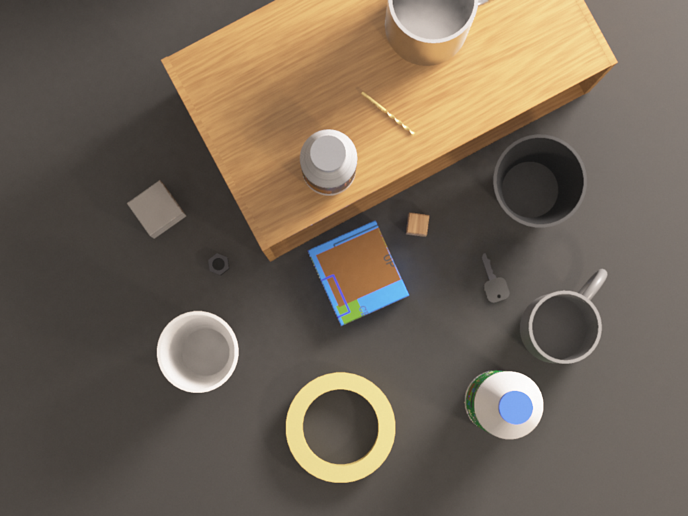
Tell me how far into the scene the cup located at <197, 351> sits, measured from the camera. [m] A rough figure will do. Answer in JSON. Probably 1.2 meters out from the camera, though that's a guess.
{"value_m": 1.6}
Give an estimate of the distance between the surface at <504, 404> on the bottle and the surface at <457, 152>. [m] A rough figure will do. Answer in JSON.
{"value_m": 0.3}
